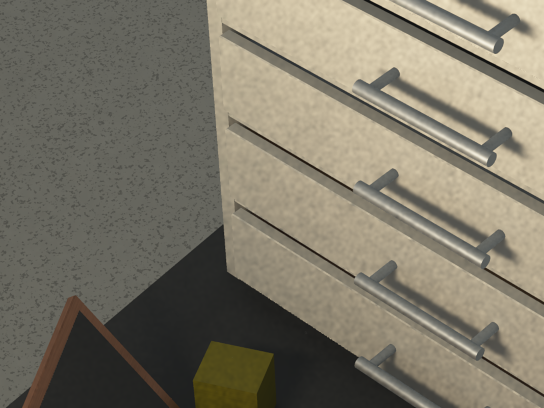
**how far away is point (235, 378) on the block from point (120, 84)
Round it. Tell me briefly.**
Looks like 1.9 m.

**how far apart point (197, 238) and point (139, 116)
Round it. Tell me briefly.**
0.3 m or so.

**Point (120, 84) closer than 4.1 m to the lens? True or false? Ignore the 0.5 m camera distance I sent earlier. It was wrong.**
True.

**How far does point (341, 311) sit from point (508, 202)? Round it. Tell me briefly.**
Roughly 0.3 m.

